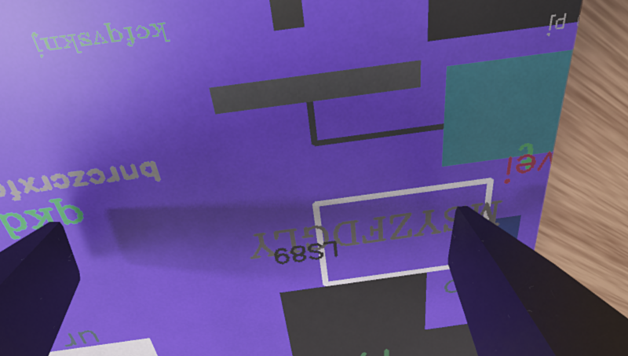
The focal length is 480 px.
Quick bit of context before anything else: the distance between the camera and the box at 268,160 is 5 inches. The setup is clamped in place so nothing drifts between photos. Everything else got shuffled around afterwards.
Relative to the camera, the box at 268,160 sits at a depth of 5 inches.
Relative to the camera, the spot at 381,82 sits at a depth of 5 inches.
